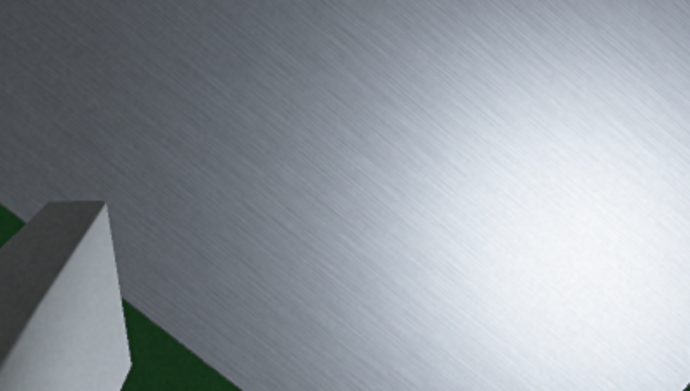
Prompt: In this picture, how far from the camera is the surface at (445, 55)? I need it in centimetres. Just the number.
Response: 42.2

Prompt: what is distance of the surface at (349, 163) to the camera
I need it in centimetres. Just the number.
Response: 44

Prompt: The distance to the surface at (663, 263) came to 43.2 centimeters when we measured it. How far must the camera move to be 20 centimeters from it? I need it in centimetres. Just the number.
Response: 23.2

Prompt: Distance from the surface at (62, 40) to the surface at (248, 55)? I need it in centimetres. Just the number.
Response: 8.8

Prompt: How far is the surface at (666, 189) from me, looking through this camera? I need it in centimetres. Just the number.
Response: 42.4

